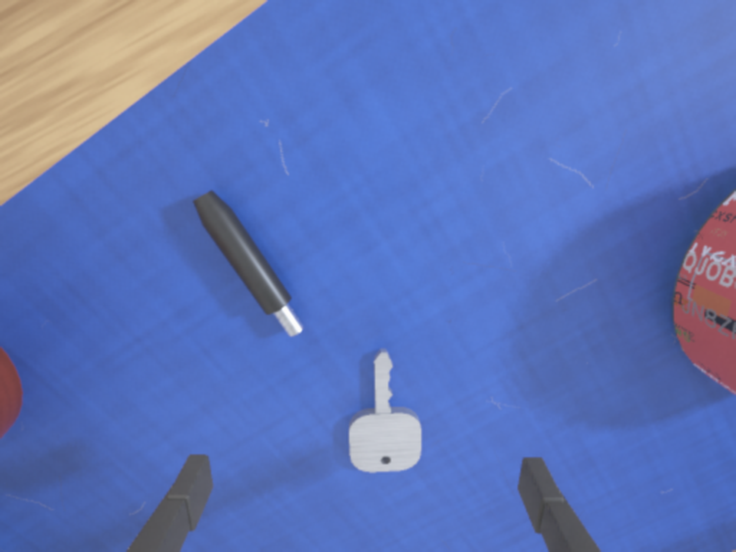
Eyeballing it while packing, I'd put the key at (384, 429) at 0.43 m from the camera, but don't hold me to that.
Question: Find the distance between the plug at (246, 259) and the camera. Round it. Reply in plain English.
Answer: The depth of the plug at (246, 259) is 0.12 m.

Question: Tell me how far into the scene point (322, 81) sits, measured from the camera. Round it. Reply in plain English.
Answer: The z-distance from the camera to point (322, 81) is 0.11 m.

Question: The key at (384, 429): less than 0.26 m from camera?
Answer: Yes.

